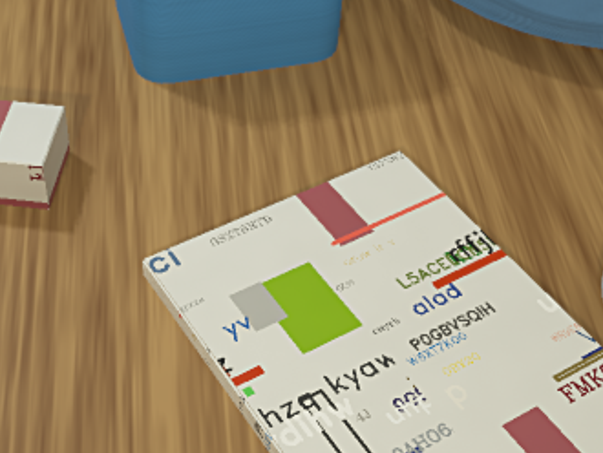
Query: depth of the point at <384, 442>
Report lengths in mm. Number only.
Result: 440
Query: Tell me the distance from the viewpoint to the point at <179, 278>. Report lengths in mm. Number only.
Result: 490
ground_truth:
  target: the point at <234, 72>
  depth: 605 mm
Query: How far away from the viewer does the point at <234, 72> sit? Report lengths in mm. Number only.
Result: 605
